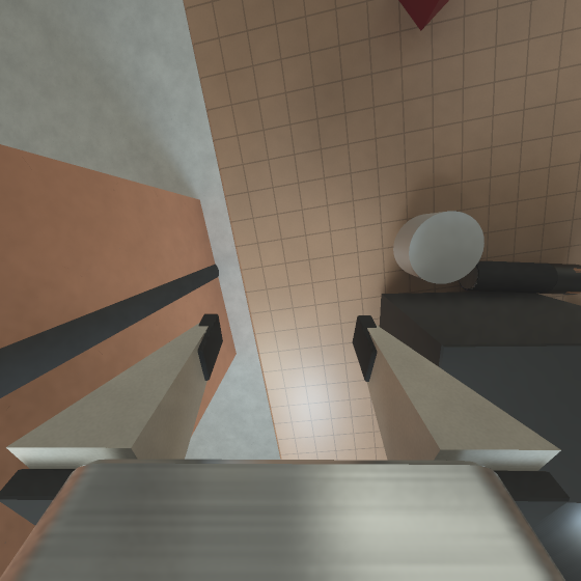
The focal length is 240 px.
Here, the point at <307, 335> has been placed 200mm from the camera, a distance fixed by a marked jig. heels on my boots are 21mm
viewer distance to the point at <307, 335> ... 200mm.
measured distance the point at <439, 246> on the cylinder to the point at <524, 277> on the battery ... 65mm.
